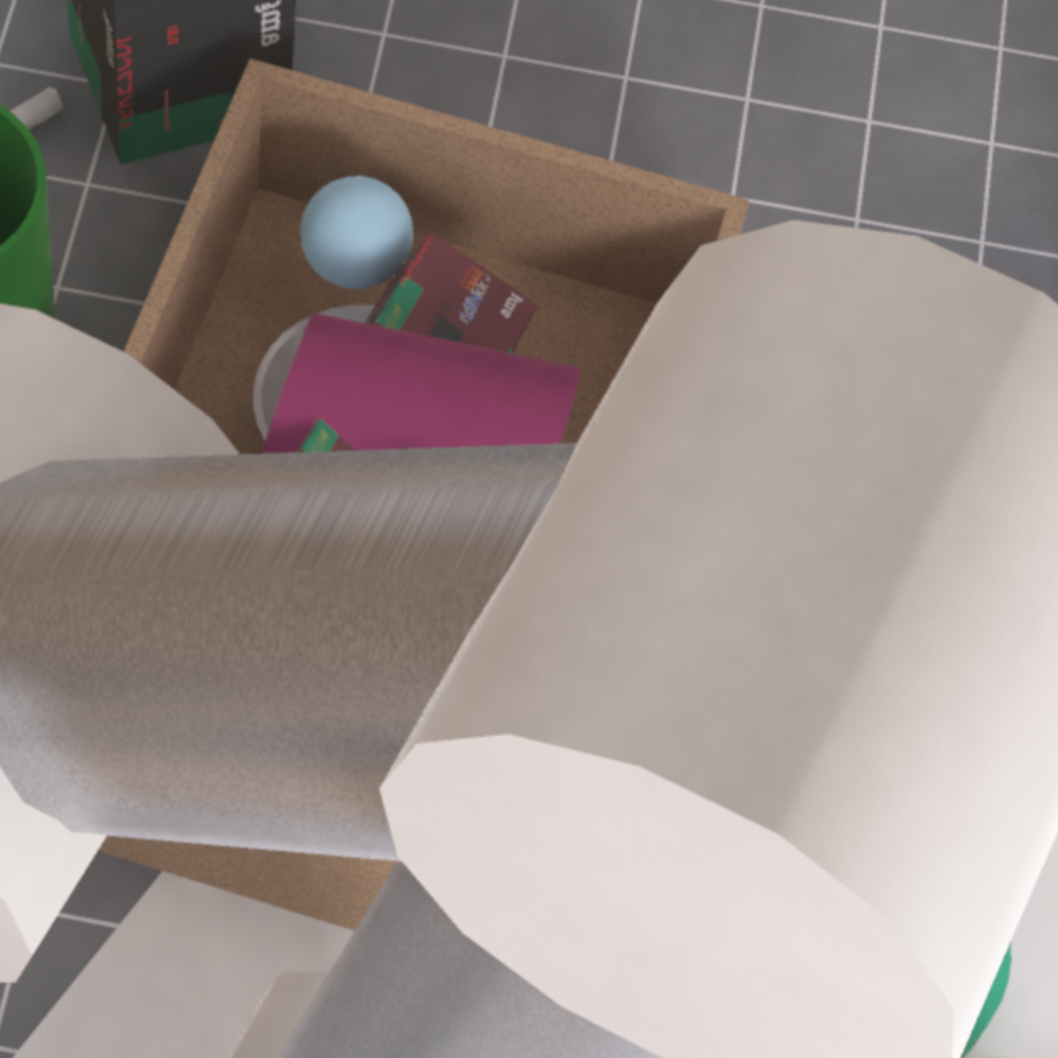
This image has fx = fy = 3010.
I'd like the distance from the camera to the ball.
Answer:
112.5 centimeters
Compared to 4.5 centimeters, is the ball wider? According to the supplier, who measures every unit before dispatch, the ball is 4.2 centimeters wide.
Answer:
No
